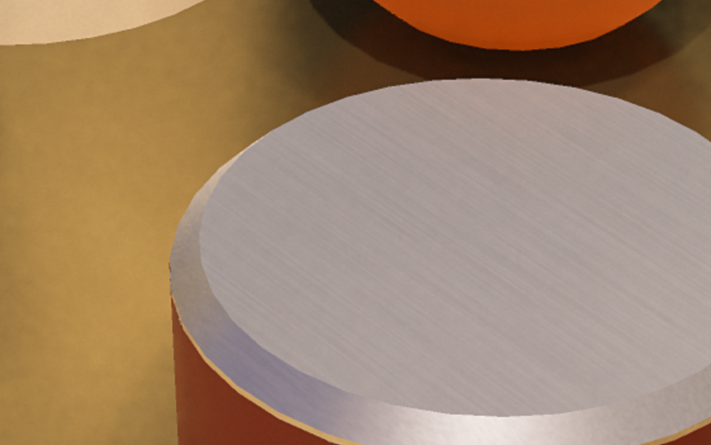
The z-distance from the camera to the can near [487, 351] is 34 centimeters.
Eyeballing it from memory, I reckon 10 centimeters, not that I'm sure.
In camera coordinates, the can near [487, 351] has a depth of 34 centimeters.
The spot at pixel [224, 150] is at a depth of 44 centimeters.
